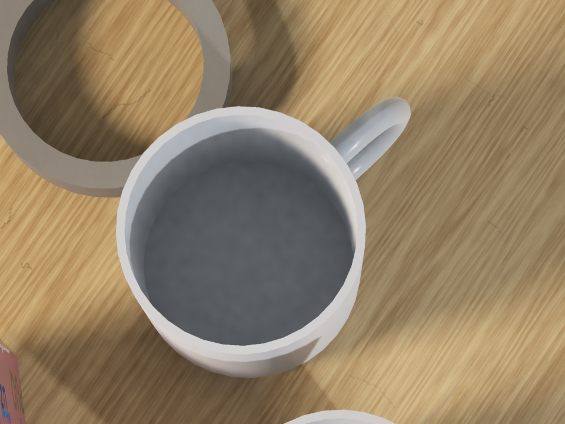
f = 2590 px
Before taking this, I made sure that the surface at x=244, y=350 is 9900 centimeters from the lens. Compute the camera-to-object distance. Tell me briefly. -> About 90.2 centimeters, going by the photo. Is 9900 centimeters a typo?
